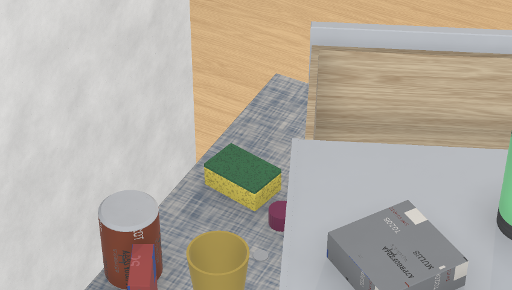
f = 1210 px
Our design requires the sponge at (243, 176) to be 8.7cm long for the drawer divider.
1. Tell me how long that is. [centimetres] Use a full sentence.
The true length of the sponge at (243, 176), not its pixel size, is 10 centimeters.
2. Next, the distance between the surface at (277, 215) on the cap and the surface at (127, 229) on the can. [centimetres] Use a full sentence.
The segment joining the surface at (277, 215) on the cap and the surface at (127, 229) on the can has a length of 23.1 centimeters.
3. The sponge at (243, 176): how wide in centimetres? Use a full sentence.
Edge to edge, the sponge at (243, 176) spans 6.7 centimeters.
